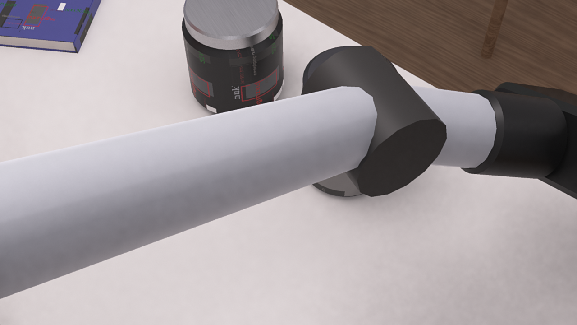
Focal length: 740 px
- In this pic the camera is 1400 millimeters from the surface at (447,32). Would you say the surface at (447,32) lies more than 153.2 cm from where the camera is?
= No.
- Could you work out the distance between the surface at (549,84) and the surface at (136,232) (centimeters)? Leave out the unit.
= 123
